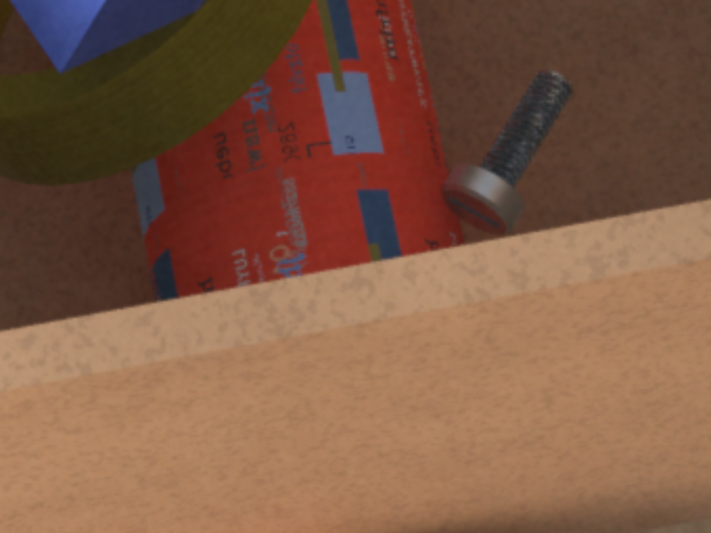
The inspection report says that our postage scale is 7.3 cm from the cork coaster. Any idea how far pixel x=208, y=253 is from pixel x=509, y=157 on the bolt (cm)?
Around 7.3 cm

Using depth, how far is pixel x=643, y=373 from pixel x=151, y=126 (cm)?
Around 12.4 cm

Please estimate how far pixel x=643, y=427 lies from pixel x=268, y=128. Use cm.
Around 11.5 cm

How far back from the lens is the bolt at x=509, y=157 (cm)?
Around 65 cm

